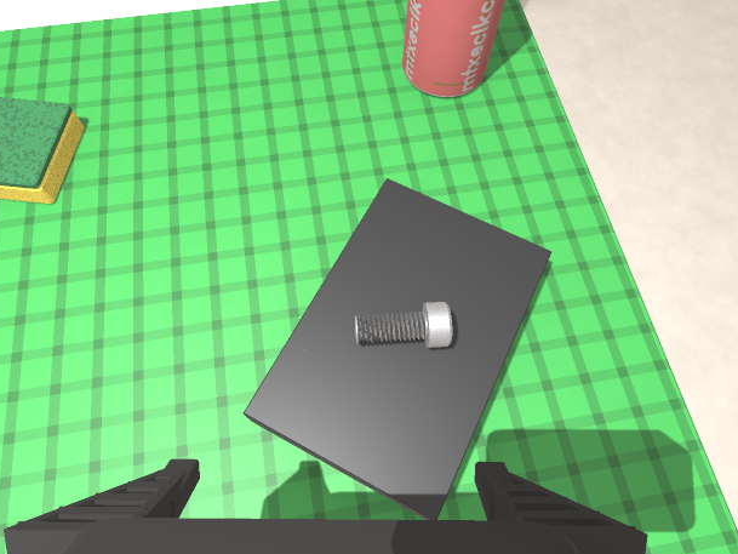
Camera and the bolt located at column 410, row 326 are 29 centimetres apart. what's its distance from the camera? 29 centimetres
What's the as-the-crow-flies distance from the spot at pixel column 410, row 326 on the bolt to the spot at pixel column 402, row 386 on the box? 3.3 centimetres
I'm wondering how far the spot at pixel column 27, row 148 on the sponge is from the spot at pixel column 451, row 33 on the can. 29.1 centimetres
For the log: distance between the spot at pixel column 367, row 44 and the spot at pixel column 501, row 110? 12.1 centimetres
